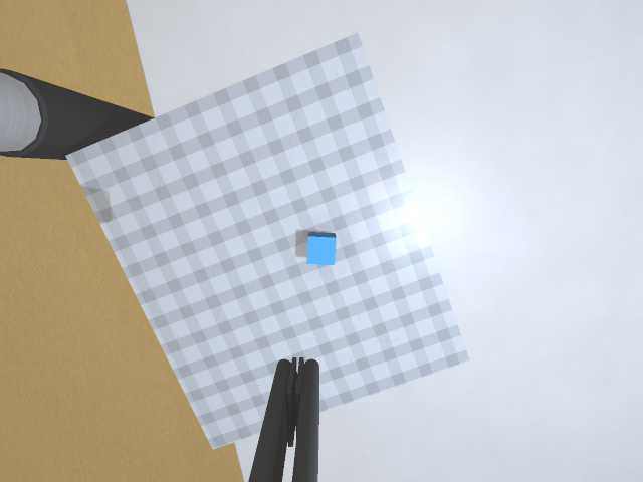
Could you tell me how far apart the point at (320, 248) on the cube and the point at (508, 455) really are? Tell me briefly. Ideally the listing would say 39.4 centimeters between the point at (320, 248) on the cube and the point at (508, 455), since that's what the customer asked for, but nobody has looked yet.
My estimate is 37.7 centimeters.
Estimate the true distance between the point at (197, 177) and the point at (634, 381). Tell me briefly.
59.2 centimeters
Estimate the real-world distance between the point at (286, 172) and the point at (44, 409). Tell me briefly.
About 139.2 centimeters apart.
